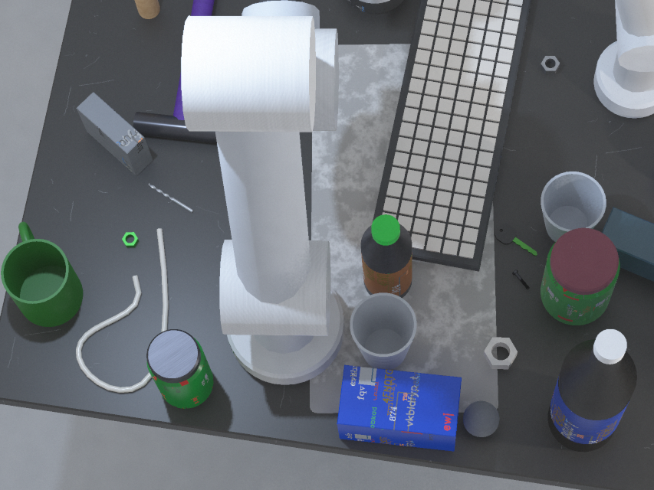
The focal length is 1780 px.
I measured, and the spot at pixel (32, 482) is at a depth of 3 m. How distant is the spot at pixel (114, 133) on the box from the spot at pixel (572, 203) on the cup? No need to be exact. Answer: It comes to 0.5 m.
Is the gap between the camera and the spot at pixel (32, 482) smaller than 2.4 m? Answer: nope
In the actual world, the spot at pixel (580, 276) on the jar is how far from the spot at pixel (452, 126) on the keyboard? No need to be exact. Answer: It comes to 0.3 m.
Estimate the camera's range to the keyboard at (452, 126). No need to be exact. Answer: The camera is 2.1 m from the keyboard at (452, 126).
